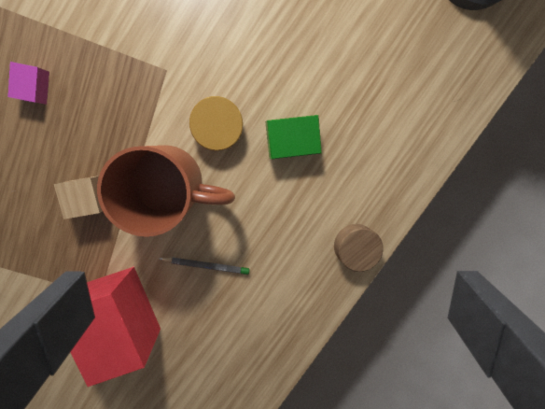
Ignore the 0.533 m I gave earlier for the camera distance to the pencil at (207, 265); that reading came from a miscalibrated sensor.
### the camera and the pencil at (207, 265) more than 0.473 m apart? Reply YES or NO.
NO

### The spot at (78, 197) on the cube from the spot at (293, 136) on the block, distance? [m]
around 0.216 m

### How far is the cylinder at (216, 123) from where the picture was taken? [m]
around 0.354 m

